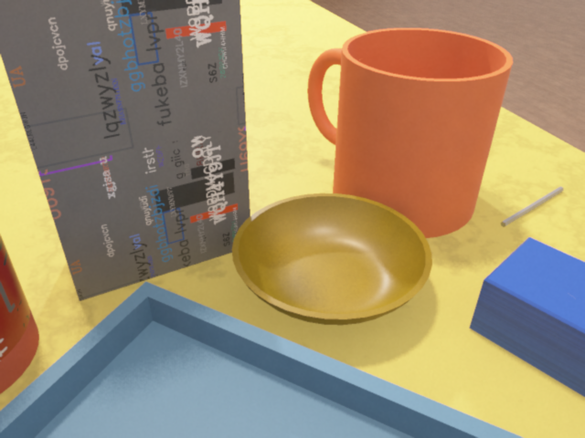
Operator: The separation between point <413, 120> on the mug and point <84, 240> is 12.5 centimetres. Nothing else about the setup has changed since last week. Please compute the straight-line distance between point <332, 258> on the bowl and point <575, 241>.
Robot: 10.7 centimetres
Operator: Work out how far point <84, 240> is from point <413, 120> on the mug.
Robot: 12.5 centimetres
